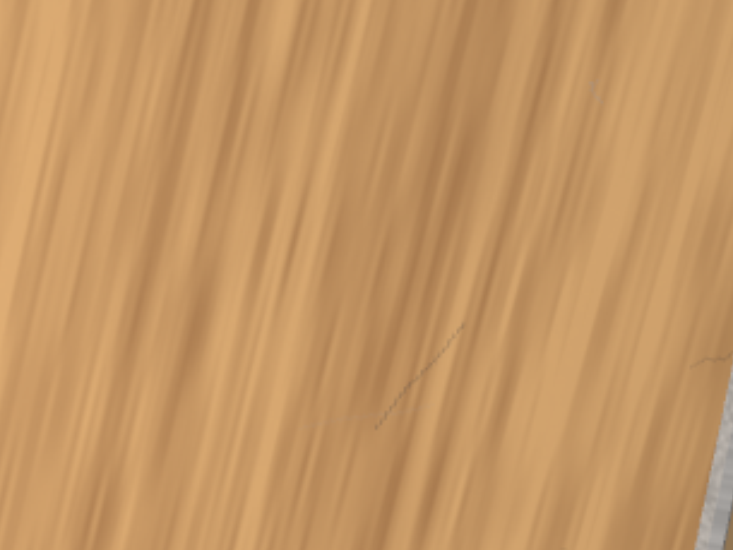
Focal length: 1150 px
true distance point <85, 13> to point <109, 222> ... 1 in
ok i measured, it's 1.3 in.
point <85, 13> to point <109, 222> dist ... 1.3 in
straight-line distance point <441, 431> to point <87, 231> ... 2.6 in
